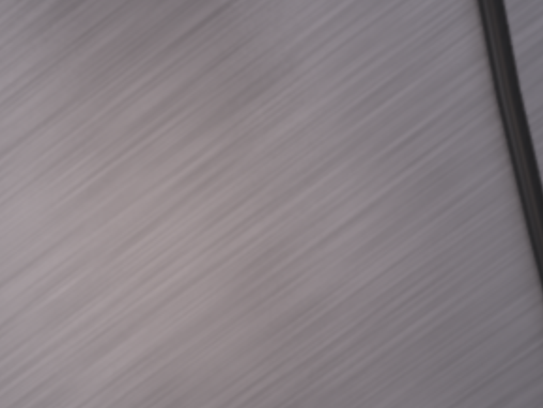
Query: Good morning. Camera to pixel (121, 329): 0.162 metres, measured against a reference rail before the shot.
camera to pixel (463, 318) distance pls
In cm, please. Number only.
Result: 16.3
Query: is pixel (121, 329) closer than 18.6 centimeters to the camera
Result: Yes
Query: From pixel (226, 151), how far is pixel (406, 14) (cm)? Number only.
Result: 4
